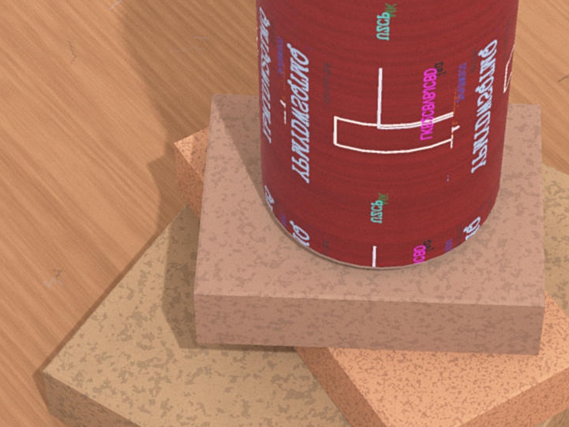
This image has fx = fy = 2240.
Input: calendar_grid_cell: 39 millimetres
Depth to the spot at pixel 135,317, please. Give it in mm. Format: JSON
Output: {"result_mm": 657}
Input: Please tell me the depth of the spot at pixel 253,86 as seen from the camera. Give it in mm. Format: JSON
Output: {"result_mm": 744}
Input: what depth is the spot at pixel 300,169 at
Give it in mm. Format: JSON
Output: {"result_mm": 581}
